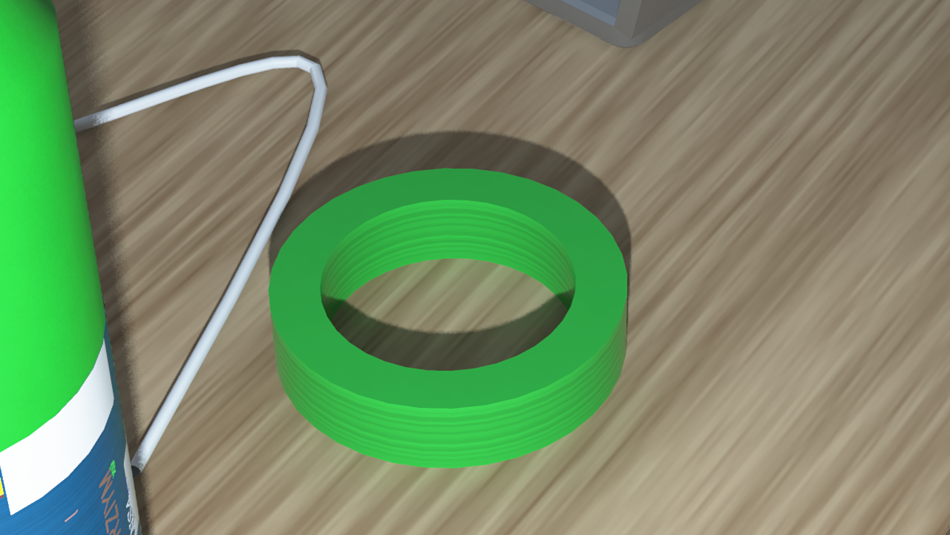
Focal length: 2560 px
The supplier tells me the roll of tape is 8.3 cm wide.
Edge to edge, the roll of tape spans 8.3 cm.
